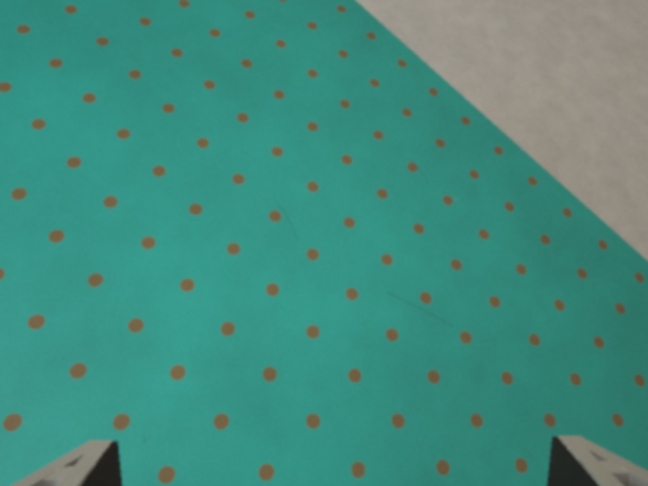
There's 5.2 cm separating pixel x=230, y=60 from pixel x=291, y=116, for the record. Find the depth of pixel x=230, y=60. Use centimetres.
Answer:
27.9 centimetres
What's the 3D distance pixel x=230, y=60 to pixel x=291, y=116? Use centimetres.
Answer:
5.2 centimetres
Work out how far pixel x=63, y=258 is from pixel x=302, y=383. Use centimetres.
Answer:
12.4 centimetres
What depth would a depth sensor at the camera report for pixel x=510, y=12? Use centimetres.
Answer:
154.2 centimetres
